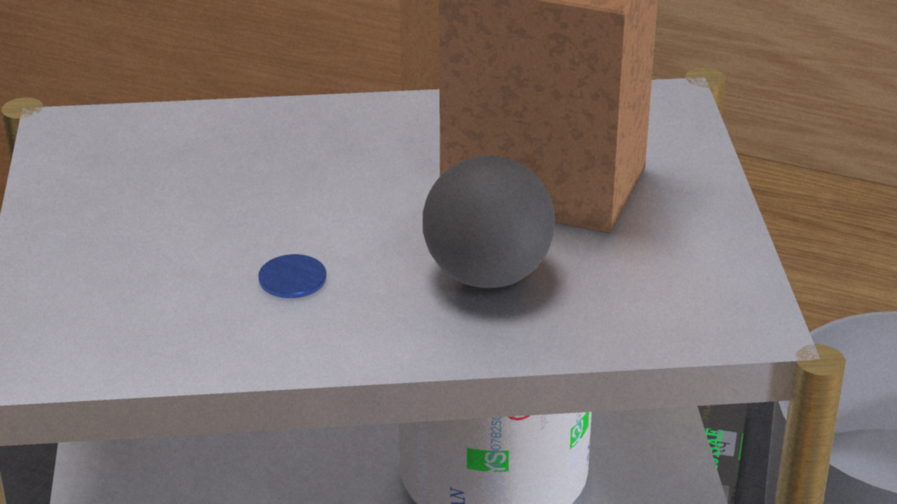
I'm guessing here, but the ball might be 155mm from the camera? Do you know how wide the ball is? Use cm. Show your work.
Distance from the camera: about 57.1 cm
Edge pixels: (422, 221), (554, 221)
Apparent size = 554 - 422 = 132 px
Focal length: about 1800 px
Real size = distance from the camera * apparent size / focal length = 57.1 * 132 / 1800 = 4.2 cm
